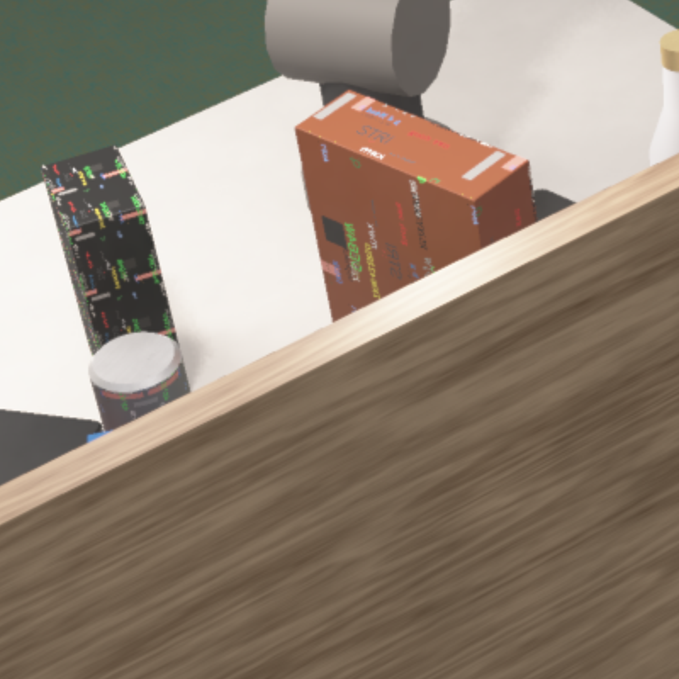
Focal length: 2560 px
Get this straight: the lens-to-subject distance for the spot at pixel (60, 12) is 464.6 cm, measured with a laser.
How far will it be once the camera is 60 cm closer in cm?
404.6
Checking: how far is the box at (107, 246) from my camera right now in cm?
200.3
